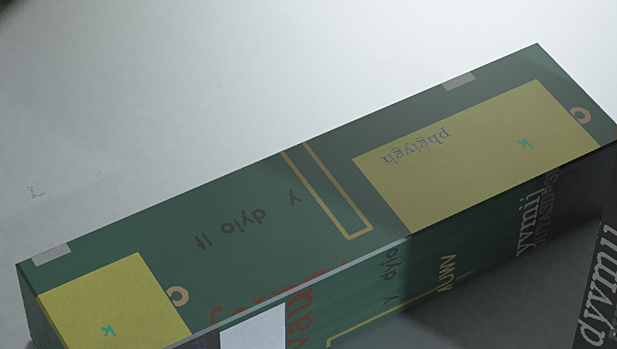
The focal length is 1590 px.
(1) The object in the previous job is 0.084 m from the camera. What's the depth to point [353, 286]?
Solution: 0.44 m
